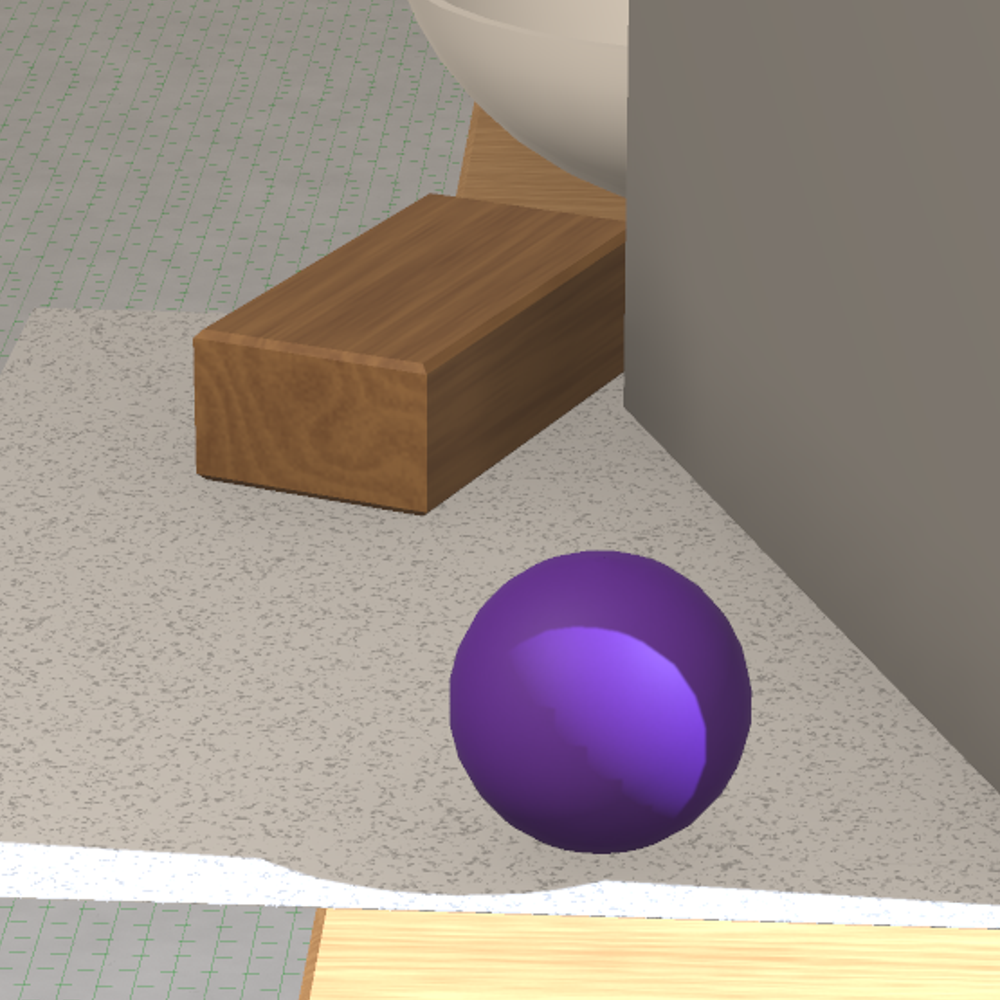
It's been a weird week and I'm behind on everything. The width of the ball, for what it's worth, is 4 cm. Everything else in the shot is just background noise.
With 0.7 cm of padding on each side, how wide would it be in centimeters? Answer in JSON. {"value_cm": 5.4}
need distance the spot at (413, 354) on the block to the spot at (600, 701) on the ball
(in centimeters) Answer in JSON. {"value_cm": 15.2}
